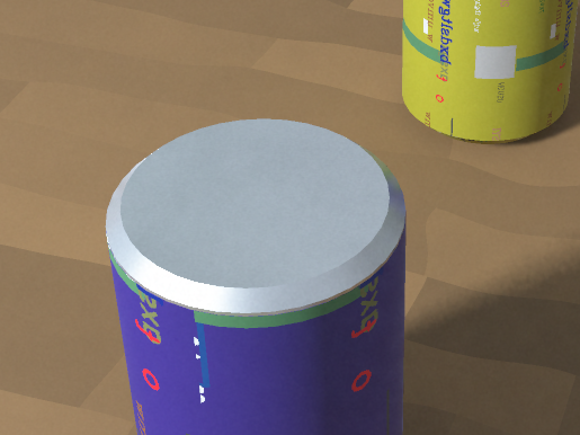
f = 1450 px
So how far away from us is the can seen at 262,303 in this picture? 330 millimeters.
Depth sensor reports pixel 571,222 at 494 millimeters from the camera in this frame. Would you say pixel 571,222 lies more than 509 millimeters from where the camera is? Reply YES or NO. NO.
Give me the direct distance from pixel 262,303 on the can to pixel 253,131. 61 millimeters.
